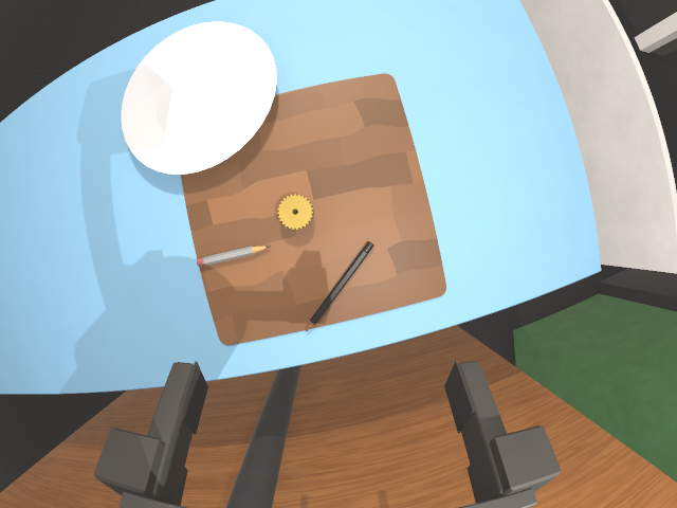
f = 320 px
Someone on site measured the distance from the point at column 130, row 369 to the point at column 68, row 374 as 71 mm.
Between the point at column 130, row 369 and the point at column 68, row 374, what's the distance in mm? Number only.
71
